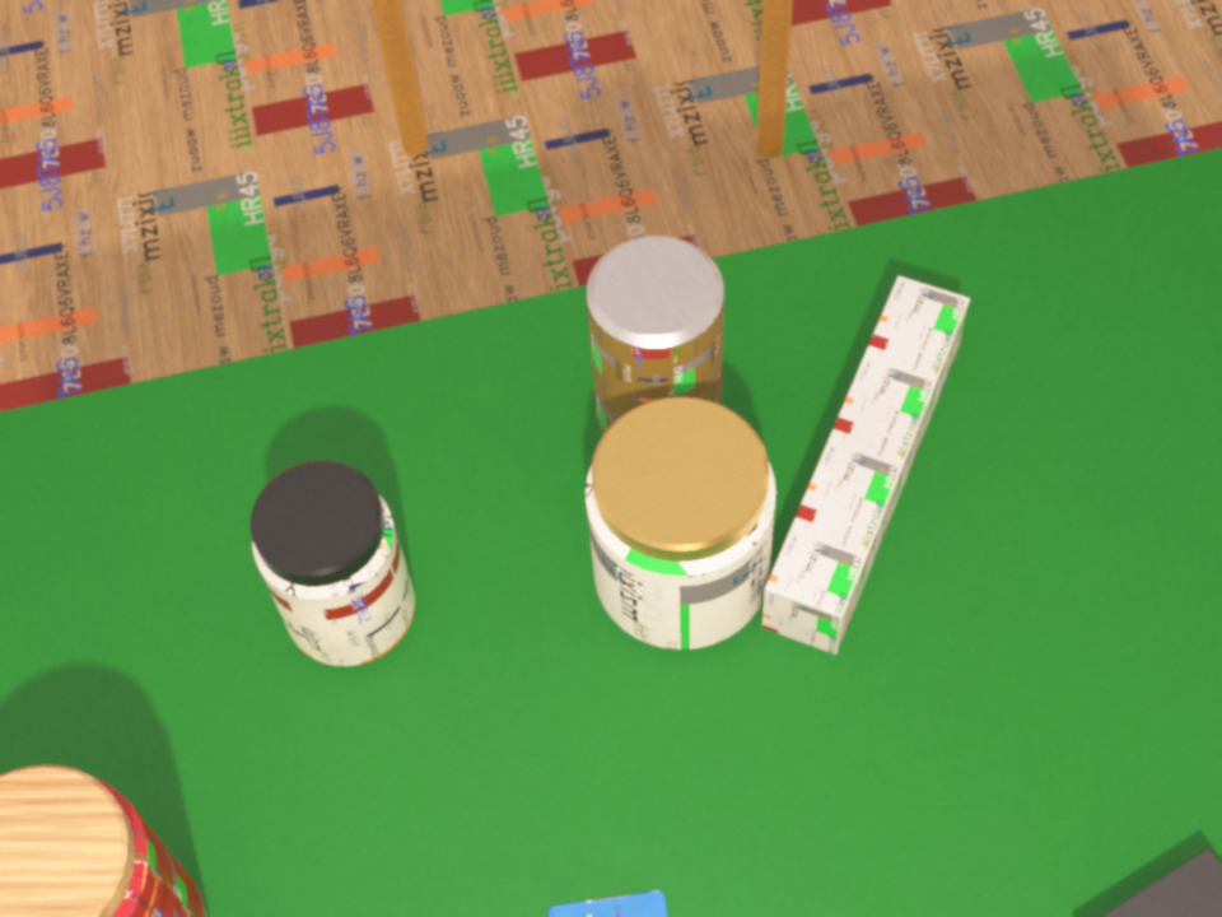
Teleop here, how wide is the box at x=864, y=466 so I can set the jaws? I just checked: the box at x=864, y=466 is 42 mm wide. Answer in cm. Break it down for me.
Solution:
True size = 4.2 cm (as stated)
There's nothing to calculate: the width is 4.2 cm.
